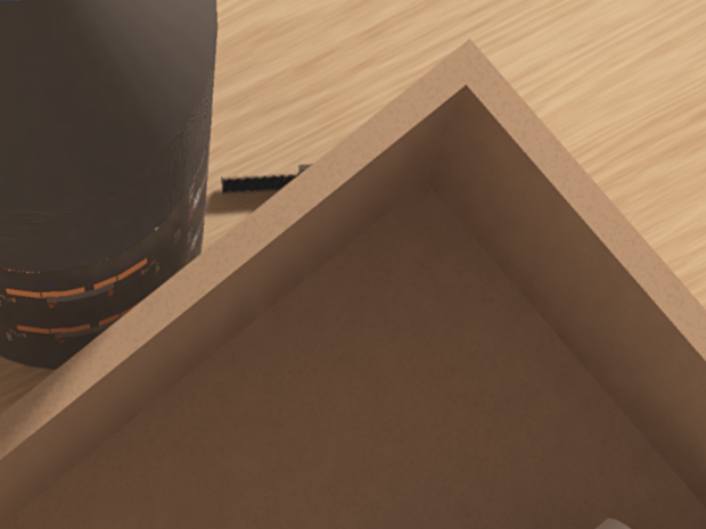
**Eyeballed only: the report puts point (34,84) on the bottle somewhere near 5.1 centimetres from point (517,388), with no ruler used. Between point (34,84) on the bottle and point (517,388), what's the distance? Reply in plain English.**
The segment joining point (34,84) on the bottle and point (517,388) has a length of 29.9 centimetres.

